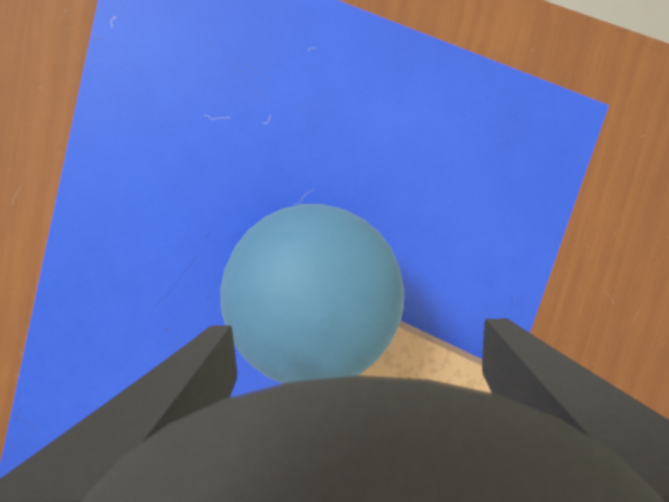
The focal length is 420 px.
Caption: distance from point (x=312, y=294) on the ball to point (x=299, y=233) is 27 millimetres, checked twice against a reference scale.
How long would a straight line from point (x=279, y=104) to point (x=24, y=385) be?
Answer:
212 millimetres
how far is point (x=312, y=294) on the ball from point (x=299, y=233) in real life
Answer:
27 millimetres
